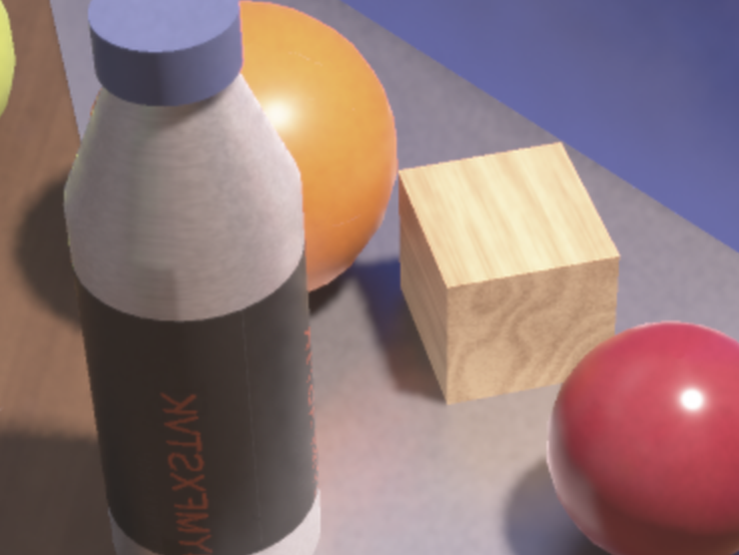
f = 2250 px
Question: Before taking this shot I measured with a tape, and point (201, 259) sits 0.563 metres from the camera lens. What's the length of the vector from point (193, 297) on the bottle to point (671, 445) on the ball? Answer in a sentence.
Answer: Between point (193, 297) on the bottle and point (671, 445) on the ball, the distance is 0.137 metres.

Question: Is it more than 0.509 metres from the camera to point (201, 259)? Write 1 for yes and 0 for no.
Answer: 1

